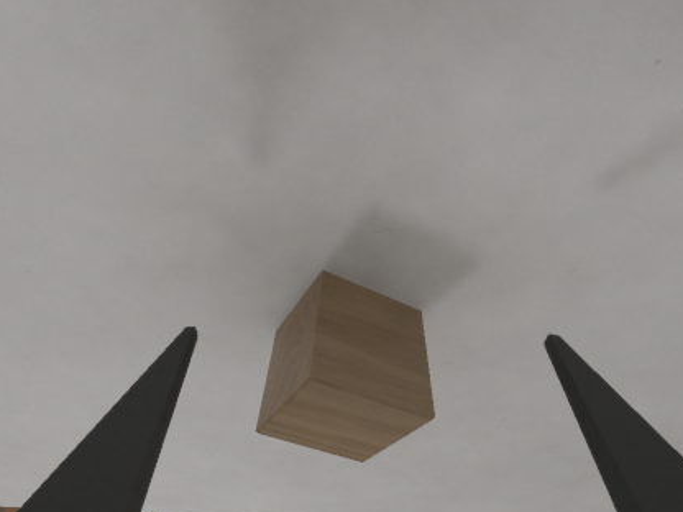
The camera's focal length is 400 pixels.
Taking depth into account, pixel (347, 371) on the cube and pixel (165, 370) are 5.3 cm apart.
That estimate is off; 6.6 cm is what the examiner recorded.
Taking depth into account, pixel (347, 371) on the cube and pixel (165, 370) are 6.6 cm apart.
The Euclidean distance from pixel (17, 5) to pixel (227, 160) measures 7.5 cm.
